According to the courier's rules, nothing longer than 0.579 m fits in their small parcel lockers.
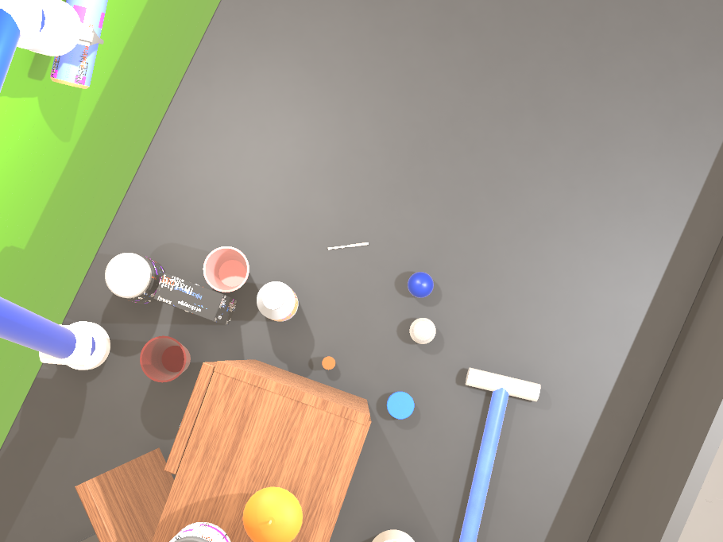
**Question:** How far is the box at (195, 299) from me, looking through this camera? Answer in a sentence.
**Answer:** It's 1.522 m away.

